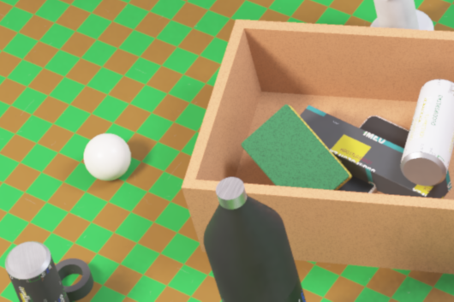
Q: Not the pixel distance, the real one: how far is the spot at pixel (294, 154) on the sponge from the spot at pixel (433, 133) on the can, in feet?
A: About 0.5 feet.
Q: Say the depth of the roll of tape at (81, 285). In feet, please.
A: About 10 feet.
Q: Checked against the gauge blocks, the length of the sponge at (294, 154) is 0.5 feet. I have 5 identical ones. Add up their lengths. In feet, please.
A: 2.5 feet.
